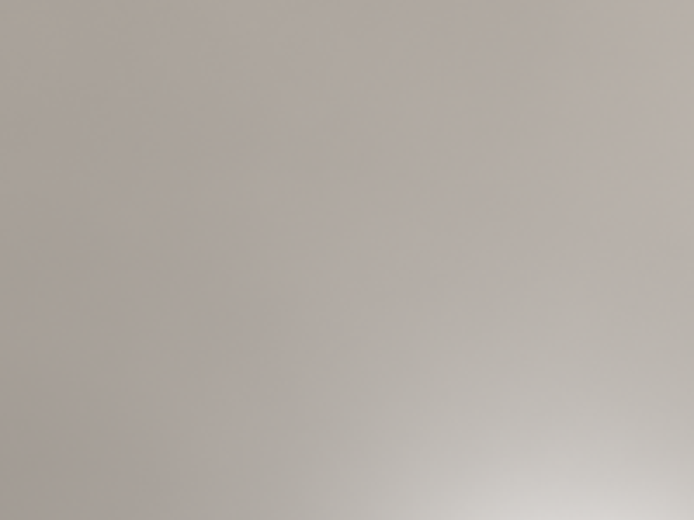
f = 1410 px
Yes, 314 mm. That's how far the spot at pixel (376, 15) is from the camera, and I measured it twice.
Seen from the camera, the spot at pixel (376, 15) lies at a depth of 314 mm.
